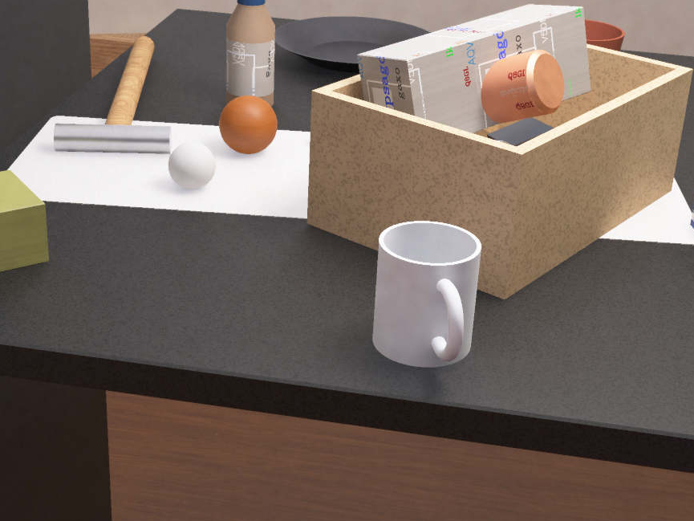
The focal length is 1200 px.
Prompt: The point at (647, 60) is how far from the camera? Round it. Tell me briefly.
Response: Roughly 44 in from the viewpoint.

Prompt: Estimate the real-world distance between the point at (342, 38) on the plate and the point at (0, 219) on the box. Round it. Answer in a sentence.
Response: I'd say 28 in.

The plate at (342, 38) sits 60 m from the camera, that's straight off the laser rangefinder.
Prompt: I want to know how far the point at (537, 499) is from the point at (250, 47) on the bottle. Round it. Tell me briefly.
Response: approx 49 in

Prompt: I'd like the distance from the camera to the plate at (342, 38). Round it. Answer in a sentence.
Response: It looks closer to 60 in, so I'd double-check that 60 m.

